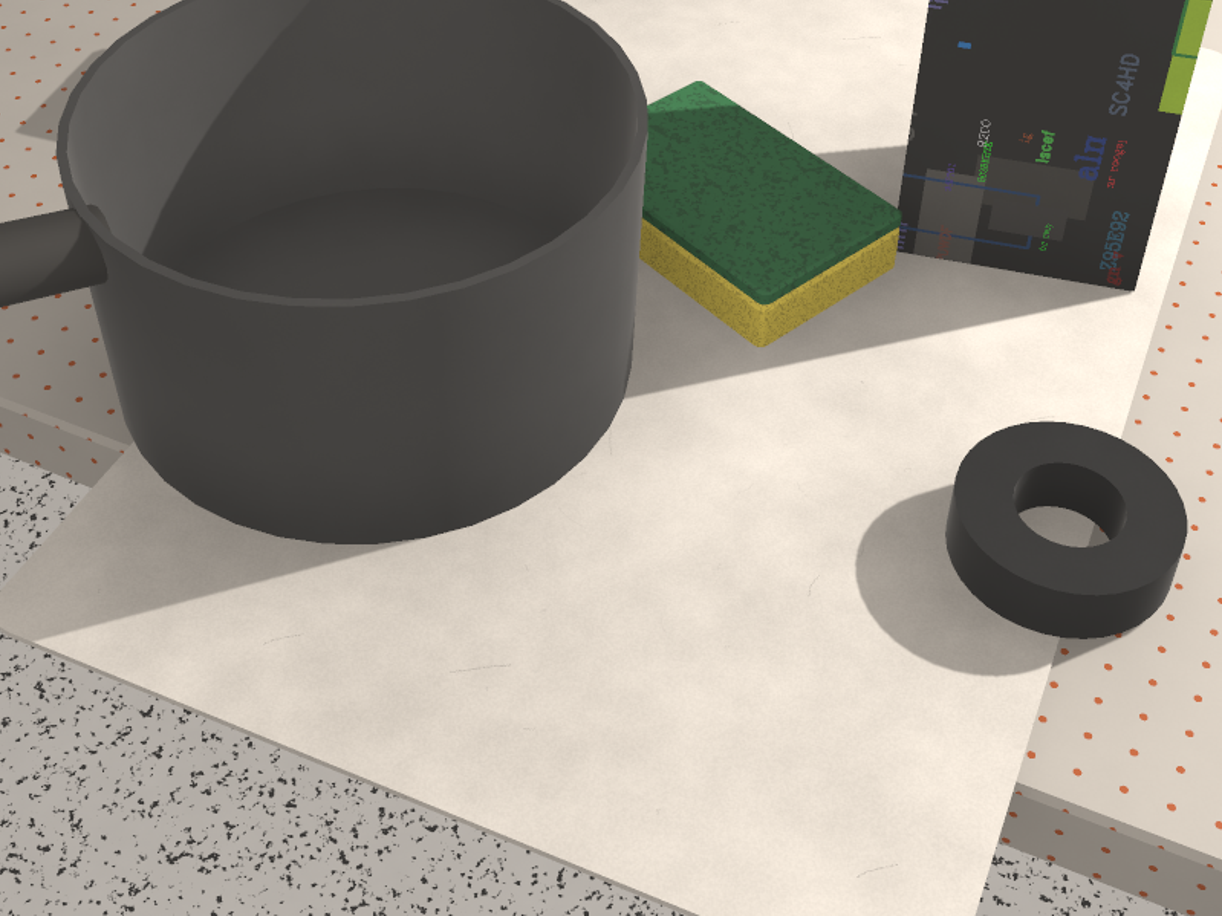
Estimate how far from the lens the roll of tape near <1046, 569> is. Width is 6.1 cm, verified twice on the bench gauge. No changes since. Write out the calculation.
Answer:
Real span = 6.1 cm (your figure)
Edges: (953, 492), (1177, 567)
Span in pixels = √((1177 - 953)² + (567 - 492)²) = 236 px
Focal length ≈ 1800 px
Distance from the camera = focal length × real span / span in pixels = 1800 × 6.1 / 236 = 46.5 cm
